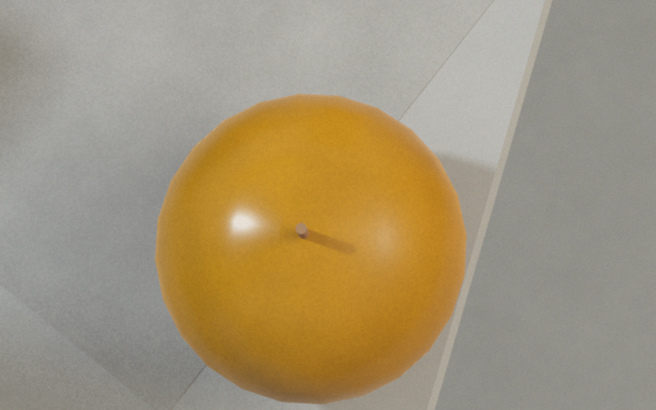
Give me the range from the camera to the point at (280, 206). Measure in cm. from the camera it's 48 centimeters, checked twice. 48 centimeters.
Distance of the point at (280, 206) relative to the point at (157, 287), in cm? 9.8 centimeters.
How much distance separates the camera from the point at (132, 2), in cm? 57.7 centimeters.
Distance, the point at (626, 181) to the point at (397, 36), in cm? 115.2 centimeters.
